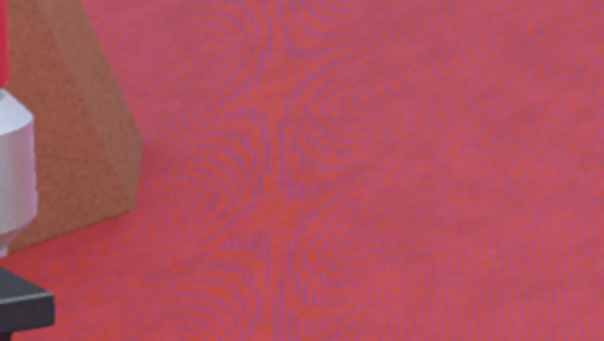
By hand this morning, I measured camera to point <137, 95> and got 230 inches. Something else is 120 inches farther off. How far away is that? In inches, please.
350 inches
